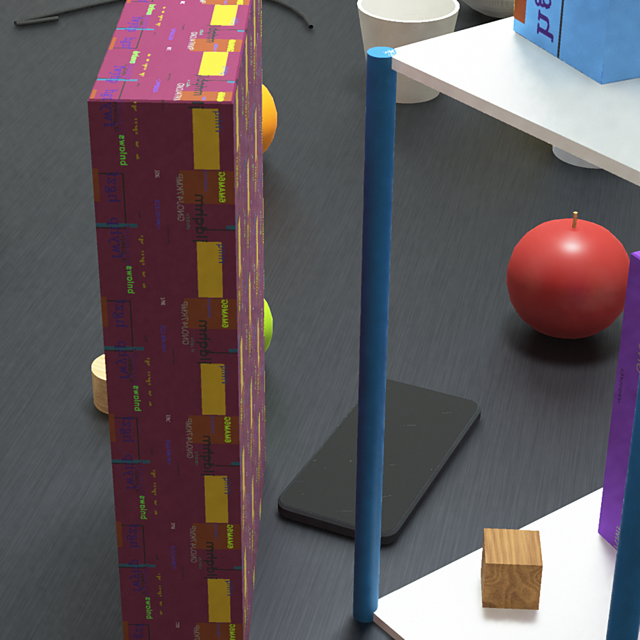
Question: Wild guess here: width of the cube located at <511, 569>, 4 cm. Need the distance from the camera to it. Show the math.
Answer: True span ≈ 3.0 cm
Edges: (480, 567), (542, 570)
Apparent span = sqrt((542 - 480)^2 + (570 - 567)^2) = 62 px
Focal length ≈ 1620 px
Depth = focal length * true span / apparent span = 1620 * 3.0 / 62 = 78.4 cm
